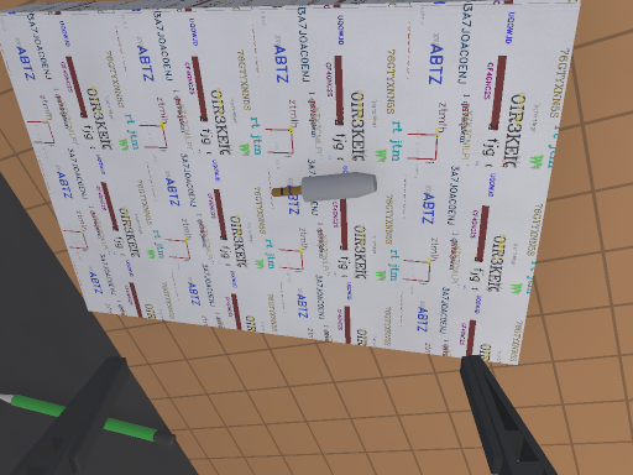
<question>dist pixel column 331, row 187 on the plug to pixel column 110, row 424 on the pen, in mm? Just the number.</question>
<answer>269</answer>
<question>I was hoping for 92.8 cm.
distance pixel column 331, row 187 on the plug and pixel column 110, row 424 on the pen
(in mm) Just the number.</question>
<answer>269</answer>
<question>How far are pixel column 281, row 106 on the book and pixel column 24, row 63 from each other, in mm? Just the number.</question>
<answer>110</answer>
